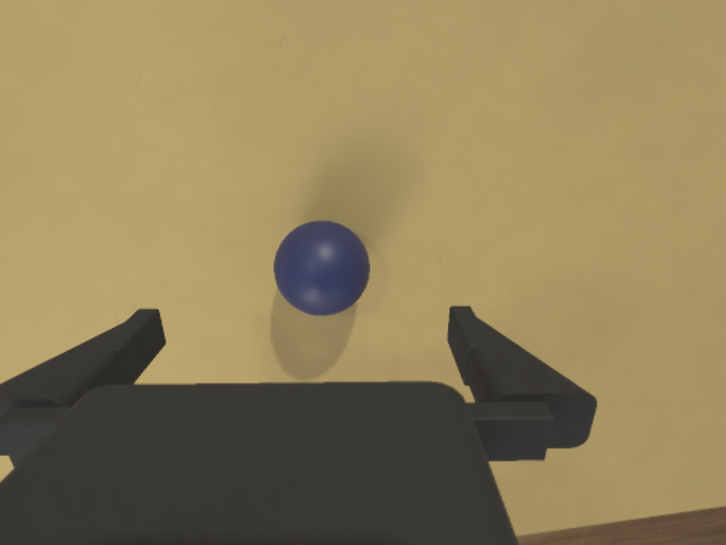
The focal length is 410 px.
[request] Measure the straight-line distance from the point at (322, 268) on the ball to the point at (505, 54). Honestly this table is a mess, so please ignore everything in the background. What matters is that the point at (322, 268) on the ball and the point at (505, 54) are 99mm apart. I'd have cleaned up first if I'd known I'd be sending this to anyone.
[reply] 99mm.
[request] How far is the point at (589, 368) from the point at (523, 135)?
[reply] ~113mm.
